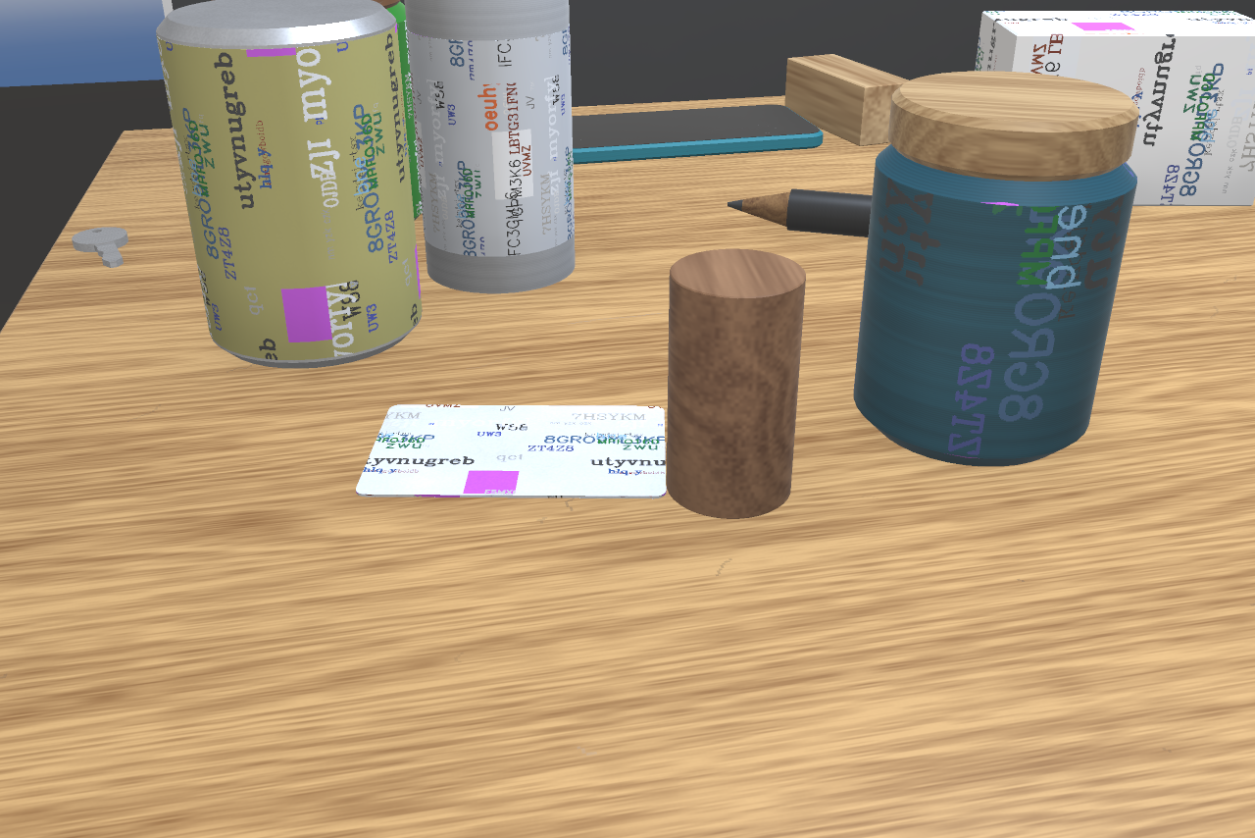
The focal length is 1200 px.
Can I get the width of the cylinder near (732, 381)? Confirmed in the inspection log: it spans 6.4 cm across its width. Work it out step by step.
Physical size ≈ 6.4 cm (from the question)
So the width is 6.4 cm.
